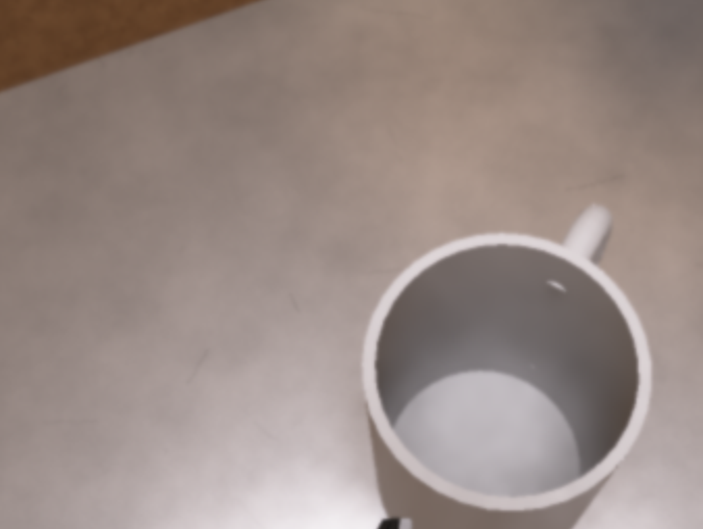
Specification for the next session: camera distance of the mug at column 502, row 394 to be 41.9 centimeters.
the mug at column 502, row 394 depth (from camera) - 34.5 centimeters.
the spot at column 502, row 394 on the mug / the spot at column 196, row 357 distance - 10.9 centimeters.
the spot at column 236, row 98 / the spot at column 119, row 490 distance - 15.8 centimeters.
